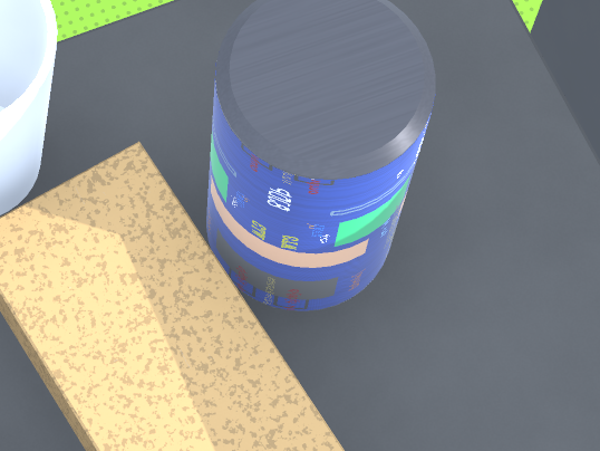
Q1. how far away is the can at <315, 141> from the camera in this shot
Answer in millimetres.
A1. 544 millimetres

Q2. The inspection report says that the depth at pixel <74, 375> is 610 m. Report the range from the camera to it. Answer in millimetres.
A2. Roughly 608 millimetres. The 610 m figure must have the wrong number or unit.

